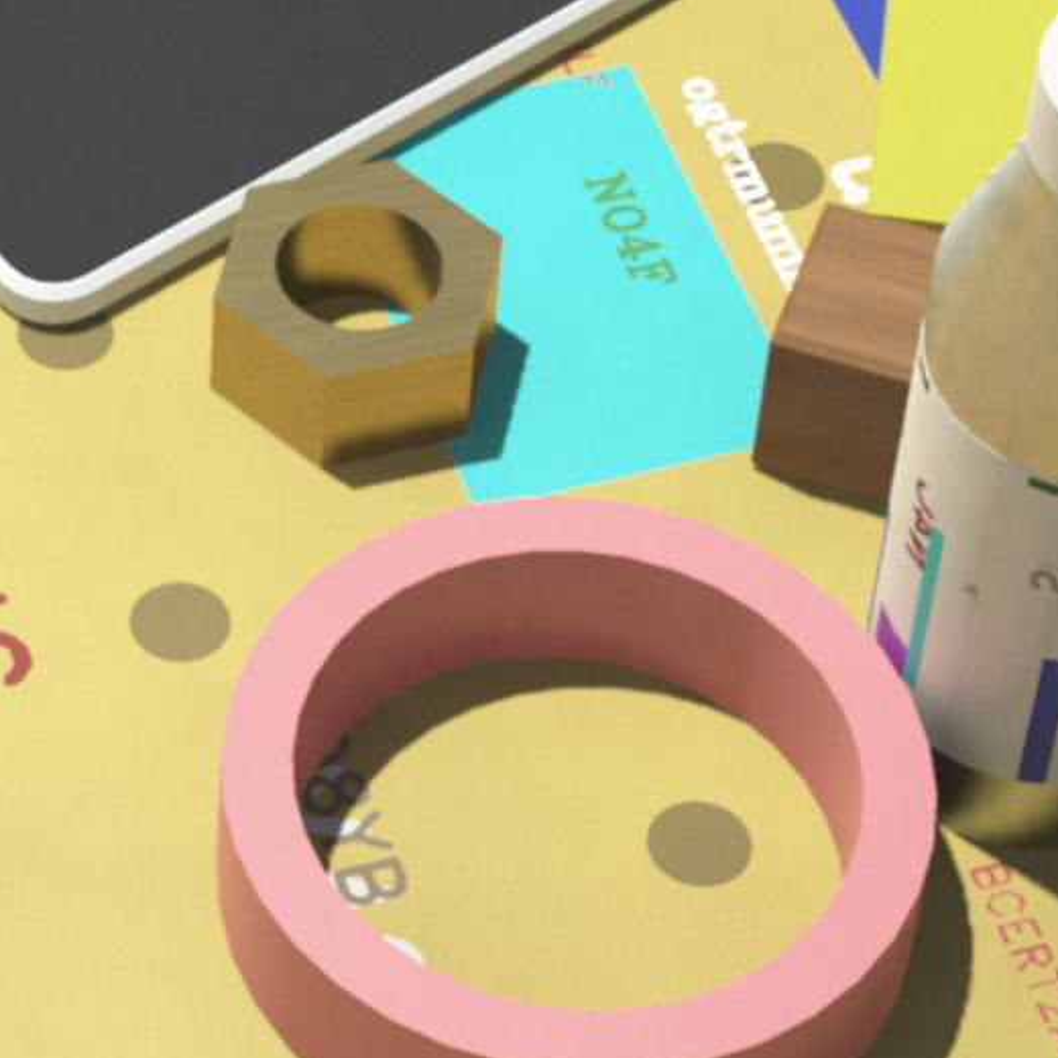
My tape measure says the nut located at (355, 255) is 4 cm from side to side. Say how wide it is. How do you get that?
Physical size ≈ 4.0 cm (as stated)
So the width is 4.0 cm.
